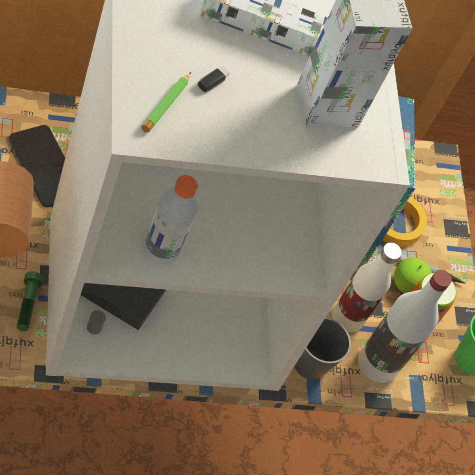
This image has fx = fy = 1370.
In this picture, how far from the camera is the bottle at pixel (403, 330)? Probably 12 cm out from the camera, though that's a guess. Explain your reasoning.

Actual size ≈ 7.4 cm
Opposite edges: (389, 310), (425, 338)
Size in pixels = √((425 - 389)² + (338 - 310)²) = 46 px
Distance from the camera = focal length × actual size / size in pixels = 1370 × 7.4 / 46 = 220.4 cm
